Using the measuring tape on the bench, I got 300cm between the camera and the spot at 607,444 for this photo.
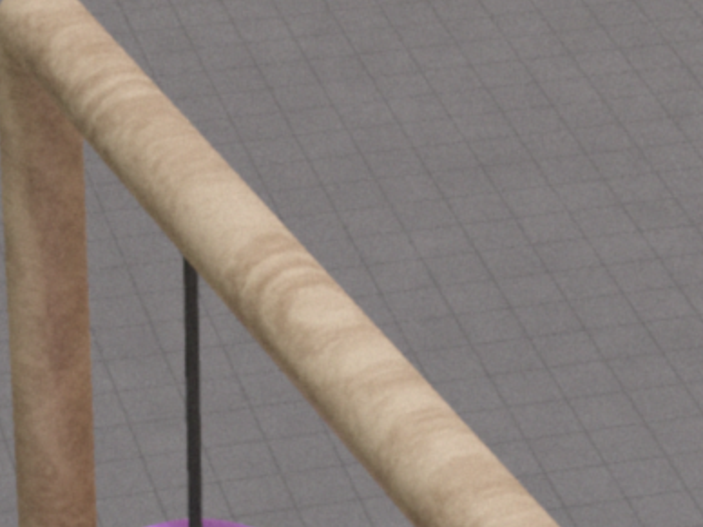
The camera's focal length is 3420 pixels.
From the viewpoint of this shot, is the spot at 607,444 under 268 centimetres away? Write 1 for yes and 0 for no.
0
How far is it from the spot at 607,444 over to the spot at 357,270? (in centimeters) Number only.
37.5
